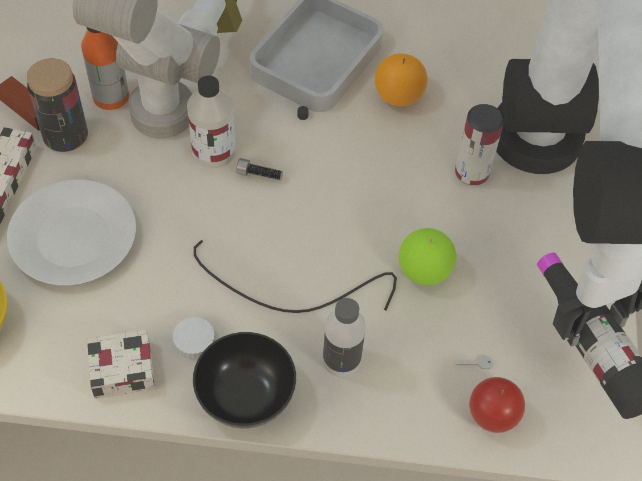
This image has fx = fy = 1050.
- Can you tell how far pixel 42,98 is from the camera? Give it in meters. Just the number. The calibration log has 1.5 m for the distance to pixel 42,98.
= 1.5
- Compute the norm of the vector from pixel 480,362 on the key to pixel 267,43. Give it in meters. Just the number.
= 0.63
